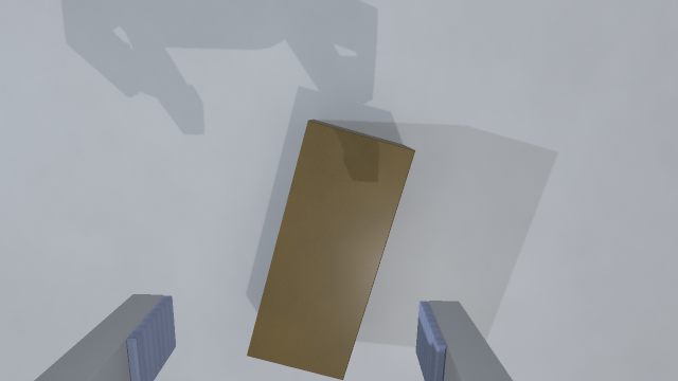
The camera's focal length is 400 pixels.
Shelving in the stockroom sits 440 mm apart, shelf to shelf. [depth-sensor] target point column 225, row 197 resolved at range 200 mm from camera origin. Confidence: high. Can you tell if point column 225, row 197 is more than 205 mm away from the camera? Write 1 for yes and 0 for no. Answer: 0
